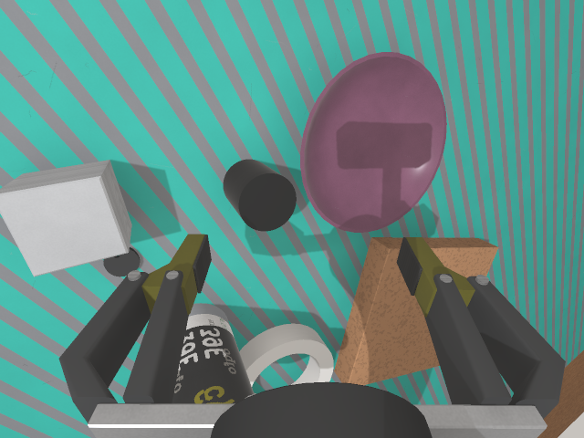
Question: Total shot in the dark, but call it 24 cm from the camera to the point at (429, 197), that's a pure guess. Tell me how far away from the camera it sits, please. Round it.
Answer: 33 cm.

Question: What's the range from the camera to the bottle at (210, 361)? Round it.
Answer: 20 cm.

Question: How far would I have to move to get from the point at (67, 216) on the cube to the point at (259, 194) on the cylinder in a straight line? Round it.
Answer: 10 cm.

